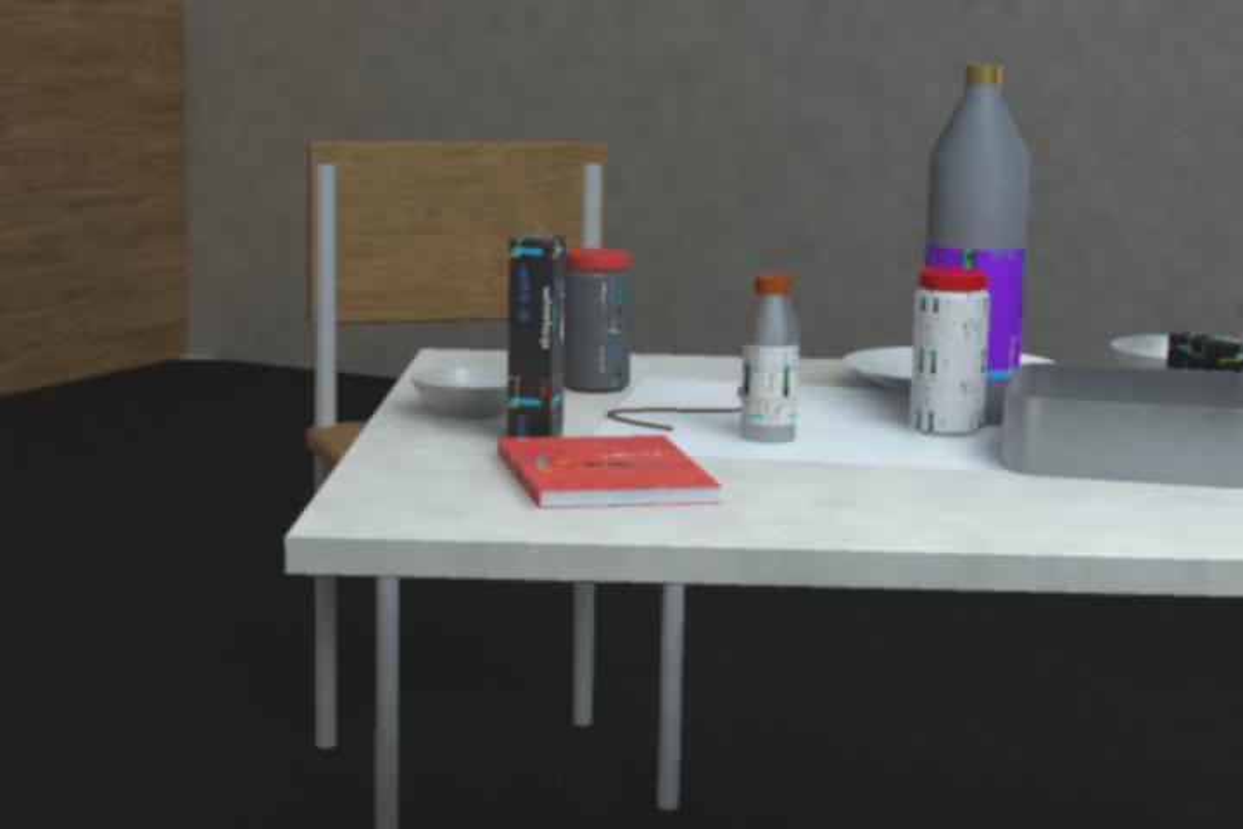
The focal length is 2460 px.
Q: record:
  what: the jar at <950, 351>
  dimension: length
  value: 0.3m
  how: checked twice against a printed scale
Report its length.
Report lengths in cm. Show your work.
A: Actual size: about 30.0 cm (your figure)
So the length is 30.0 cm.
